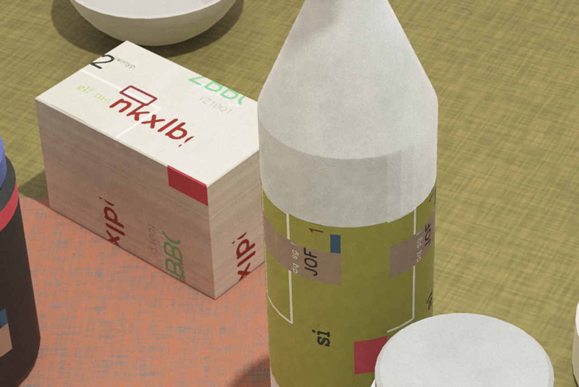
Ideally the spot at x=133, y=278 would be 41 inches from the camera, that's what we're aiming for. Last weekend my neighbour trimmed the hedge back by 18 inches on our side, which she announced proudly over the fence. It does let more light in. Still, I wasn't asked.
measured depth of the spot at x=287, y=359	32.1 inches
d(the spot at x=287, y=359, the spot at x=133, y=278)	6.6 inches
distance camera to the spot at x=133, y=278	37.8 inches
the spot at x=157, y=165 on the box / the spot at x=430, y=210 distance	7.6 inches
